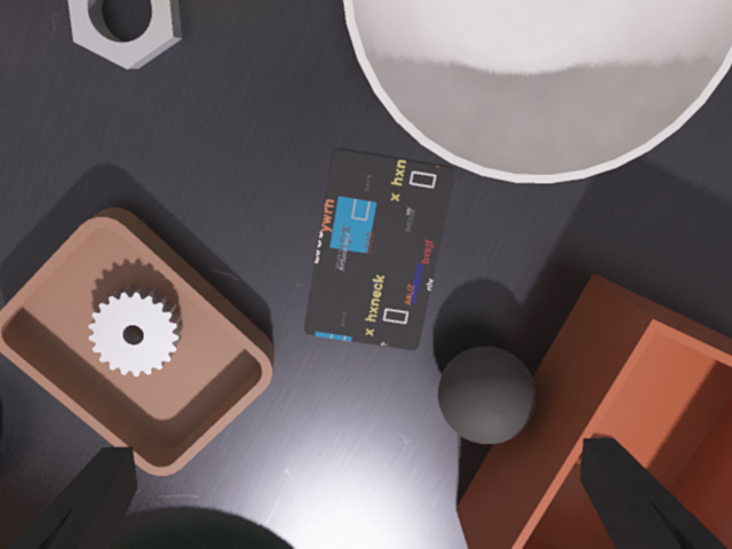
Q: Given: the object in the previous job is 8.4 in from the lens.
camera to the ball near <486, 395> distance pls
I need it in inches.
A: 12.4 in
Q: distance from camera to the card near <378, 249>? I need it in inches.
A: 13.3 in
